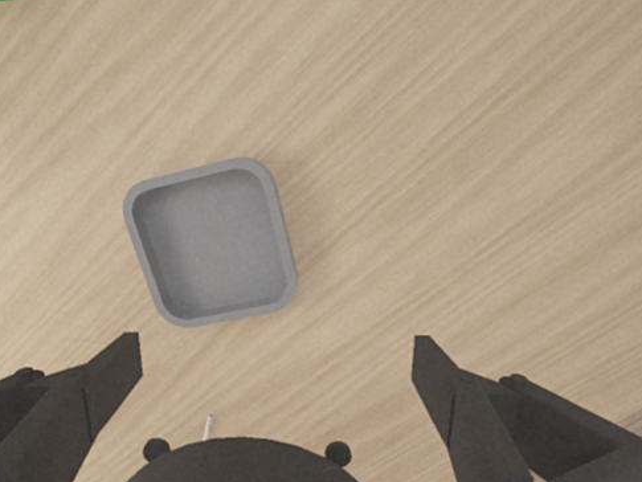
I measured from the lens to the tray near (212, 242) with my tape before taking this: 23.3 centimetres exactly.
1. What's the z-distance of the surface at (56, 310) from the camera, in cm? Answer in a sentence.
The depth is 24.7 centimetres.
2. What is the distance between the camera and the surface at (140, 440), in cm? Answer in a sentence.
The depth is 27.4 centimetres.
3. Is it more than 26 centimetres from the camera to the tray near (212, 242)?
no
